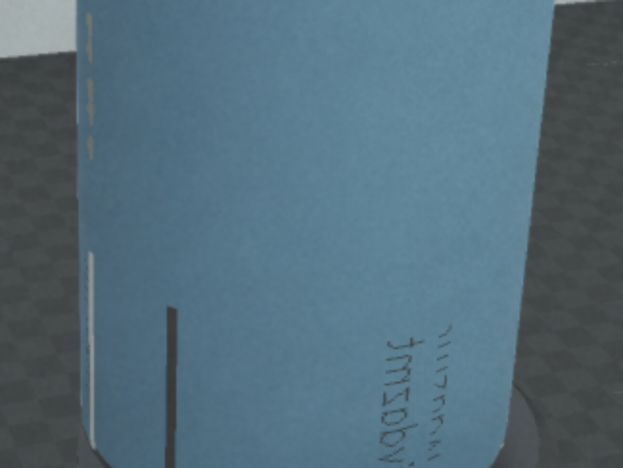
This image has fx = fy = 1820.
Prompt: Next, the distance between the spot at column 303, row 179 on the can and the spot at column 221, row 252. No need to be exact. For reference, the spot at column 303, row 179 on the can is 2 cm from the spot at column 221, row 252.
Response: 2 cm

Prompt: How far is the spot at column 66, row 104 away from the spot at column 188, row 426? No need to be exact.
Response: 37 cm

